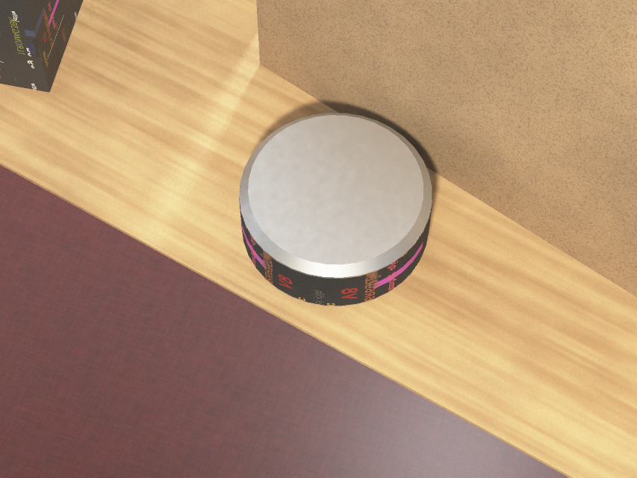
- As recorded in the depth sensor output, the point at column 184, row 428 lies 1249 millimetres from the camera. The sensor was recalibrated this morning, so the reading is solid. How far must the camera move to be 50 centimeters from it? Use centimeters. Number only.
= 74.9
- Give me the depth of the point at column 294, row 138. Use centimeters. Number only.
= 52.5
